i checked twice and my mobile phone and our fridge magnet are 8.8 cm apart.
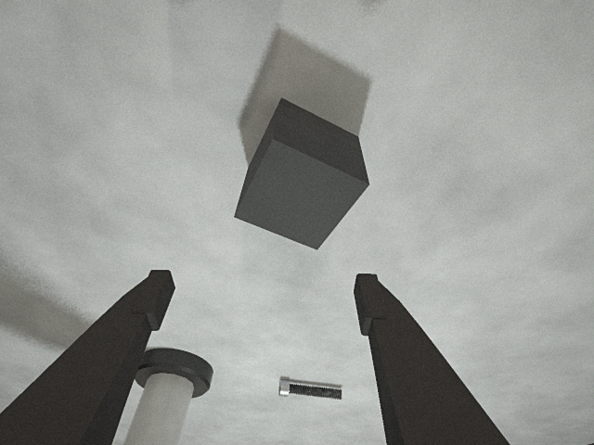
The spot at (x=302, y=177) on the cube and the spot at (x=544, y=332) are 30.4 cm apart.
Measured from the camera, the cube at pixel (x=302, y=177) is 15.5 cm away.
